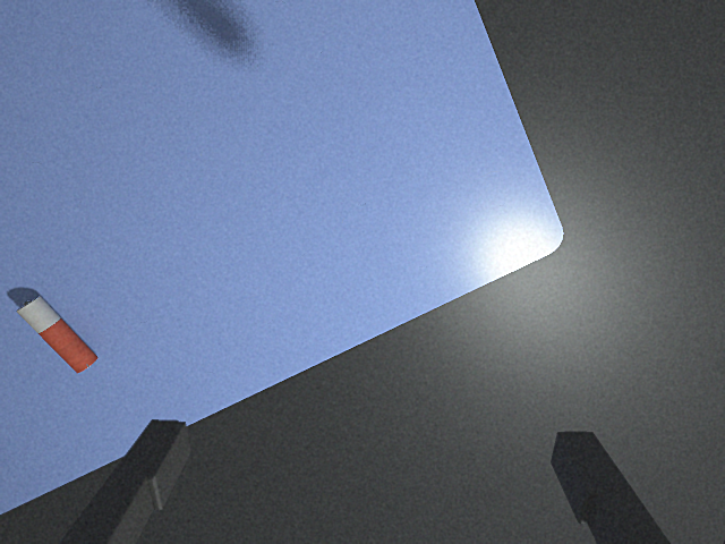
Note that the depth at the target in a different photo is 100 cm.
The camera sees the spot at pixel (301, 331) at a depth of 28.2 cm.
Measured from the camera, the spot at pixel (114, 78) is 22.4 cm away.
